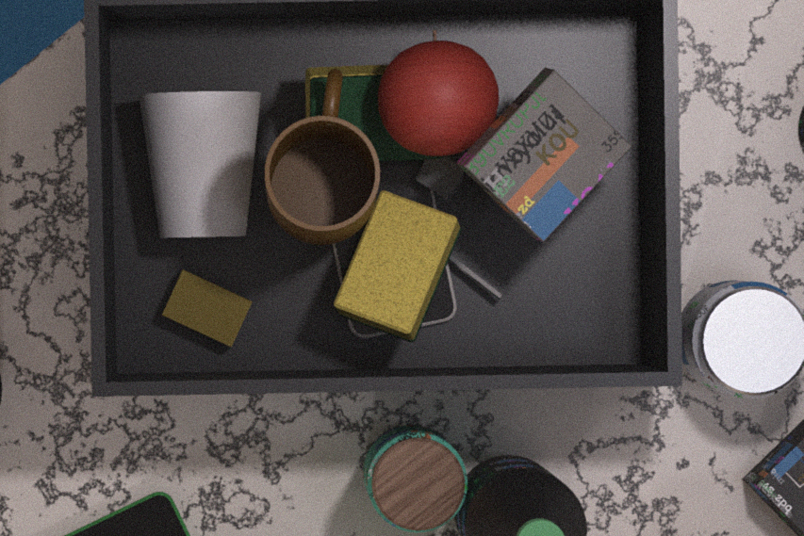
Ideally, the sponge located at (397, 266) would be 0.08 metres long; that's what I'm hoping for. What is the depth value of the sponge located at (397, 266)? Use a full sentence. The sponge located at (397, 266) is at a depth of 2.39 metres.
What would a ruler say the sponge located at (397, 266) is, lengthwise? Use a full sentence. The longest visible dimension of the sponge located at (397, 266) is 0.09 metres.
